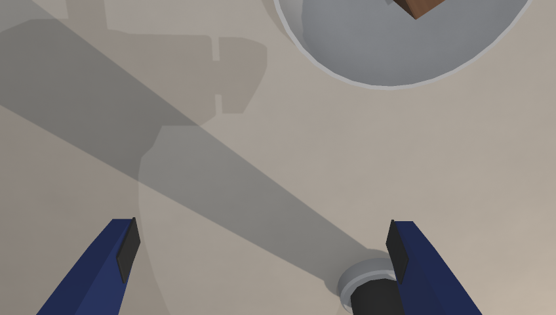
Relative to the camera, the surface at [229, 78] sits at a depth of 337 mm.
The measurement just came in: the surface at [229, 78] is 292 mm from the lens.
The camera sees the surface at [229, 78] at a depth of 292 mm.
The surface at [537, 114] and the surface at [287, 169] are 204 mm apart.
